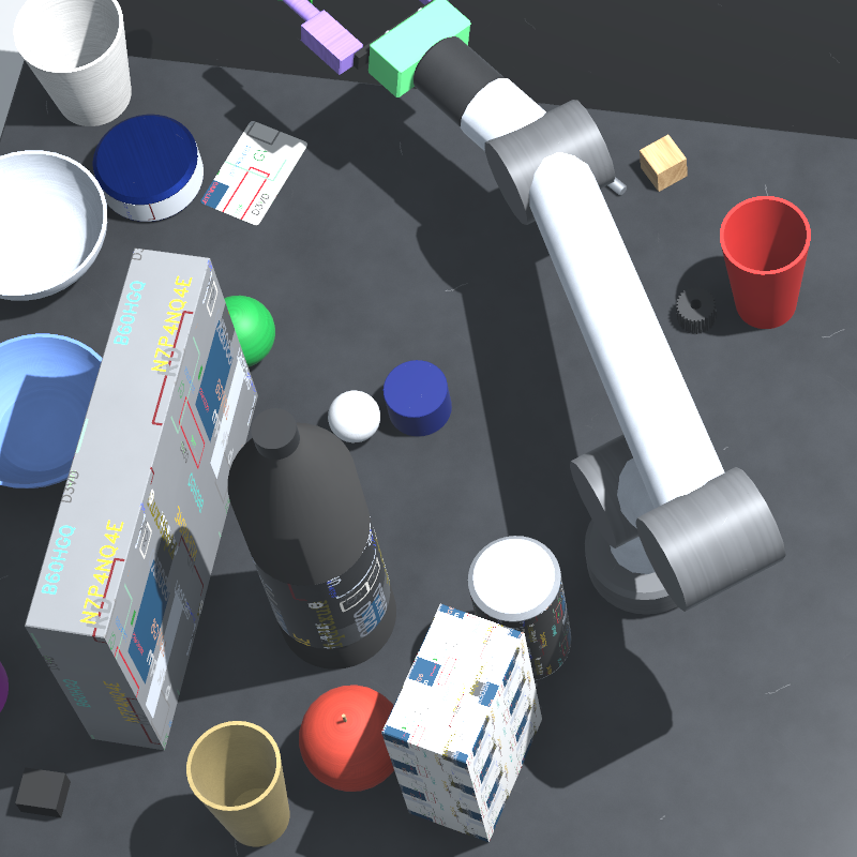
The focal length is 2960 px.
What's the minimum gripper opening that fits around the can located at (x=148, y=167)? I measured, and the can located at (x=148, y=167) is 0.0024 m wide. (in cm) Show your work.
0.0024 m can't be right, so I'll go by the picture.
Distance from the camera ≈ 236.1 cm
Endpoints: (101, 189), (196, 146)
Size in pixels = √((196 - 101)² + (189 - 146)²) = 104 px
Actual size = distance from the camera · size in pixels / focal length = 236.1 · 104 / 2960 = 8.3 cm
